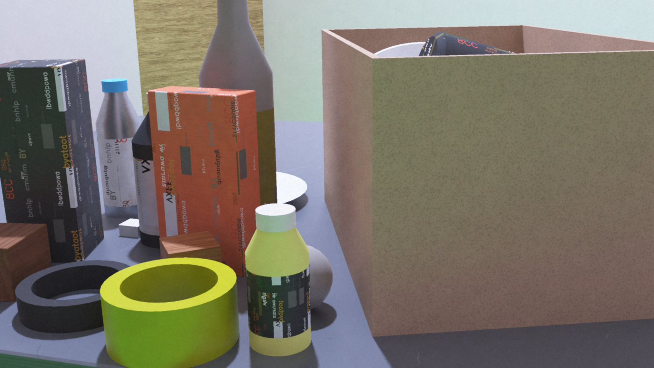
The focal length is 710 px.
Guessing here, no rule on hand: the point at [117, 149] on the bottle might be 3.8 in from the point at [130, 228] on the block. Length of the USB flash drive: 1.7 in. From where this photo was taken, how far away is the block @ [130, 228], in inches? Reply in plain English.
Relative to the camera, the block @ [130, 228] sits at a depth of 31.5 in.
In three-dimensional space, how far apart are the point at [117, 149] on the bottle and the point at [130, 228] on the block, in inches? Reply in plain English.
The direct distance between the point at [117, 149] on the bottle and the point at [130, 228] on the block works out to 4.2 in.
